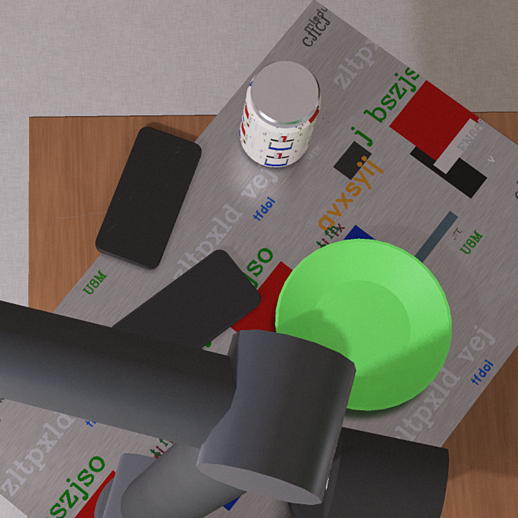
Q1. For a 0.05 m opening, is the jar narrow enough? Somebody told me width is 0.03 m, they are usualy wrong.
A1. Nope

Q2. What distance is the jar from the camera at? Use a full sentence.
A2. The z-distance from the camera to the jar is 1.82 m.

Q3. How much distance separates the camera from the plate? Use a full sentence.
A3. The camera depth at the plate is 1.89 m.

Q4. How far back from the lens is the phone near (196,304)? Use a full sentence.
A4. Seen from the camera, the phone near (196,304) lies at a depth of 1.9 m.

